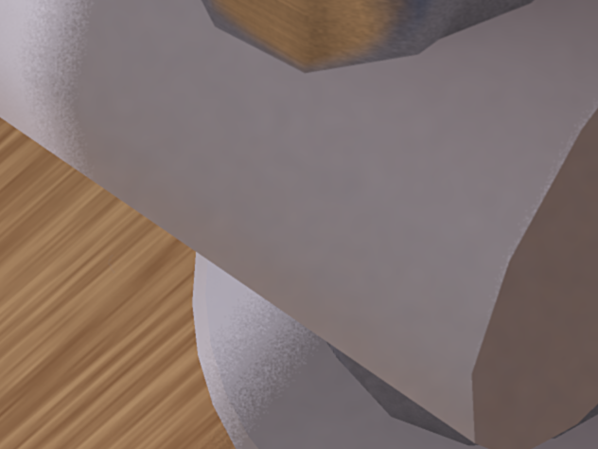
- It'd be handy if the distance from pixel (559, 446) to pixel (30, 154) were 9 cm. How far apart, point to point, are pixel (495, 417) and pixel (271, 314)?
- Close to 15.5 cm.
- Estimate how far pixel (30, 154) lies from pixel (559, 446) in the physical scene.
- About 16.5 cm, straight-line.
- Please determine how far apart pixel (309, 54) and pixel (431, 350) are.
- That's roughly 5.3 cm.
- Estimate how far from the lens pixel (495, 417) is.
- That's 50.7 cm.
